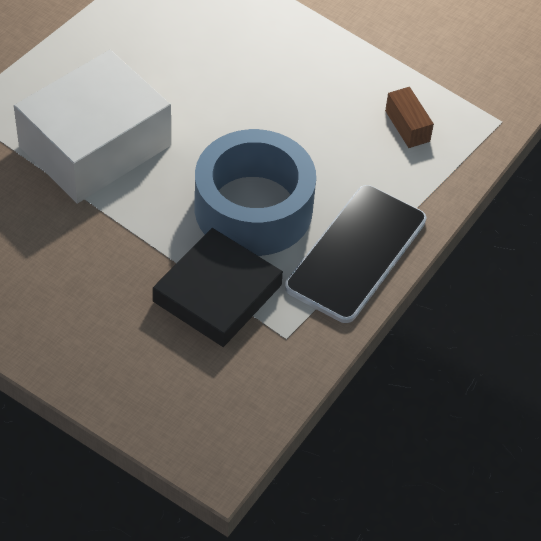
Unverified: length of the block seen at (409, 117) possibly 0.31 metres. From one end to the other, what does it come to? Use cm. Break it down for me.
Depth ≈ 145.7 cm
Edge pixels: (393, 91), (425, 142)
Size in pixels = √((425 - 393)² + (142 - 91)²) = 60 px
Focal length ≈ 1560 px
Actual size = depth × size in pixels / focal length = 145.7 × 60 / 1560 = 5.6 cm
